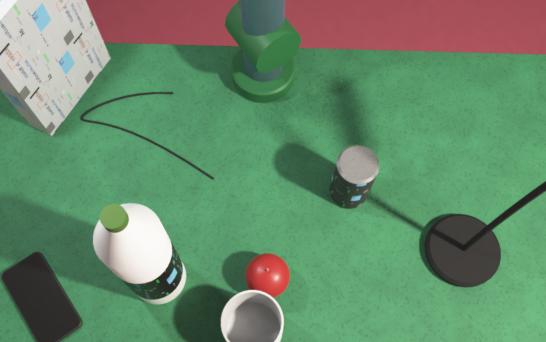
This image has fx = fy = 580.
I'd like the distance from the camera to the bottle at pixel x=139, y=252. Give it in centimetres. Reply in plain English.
The camera depth at the bottle at pixel x=139, y=252 is 70.8 centimetres.

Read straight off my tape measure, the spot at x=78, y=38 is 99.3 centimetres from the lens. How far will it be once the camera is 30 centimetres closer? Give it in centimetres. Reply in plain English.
Going by the figure you gave, it's 69.3 centimetres.

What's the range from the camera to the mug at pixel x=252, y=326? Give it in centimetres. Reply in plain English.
The depth of the mug at pixel x=252, y=326 is 92.1 centimetres.

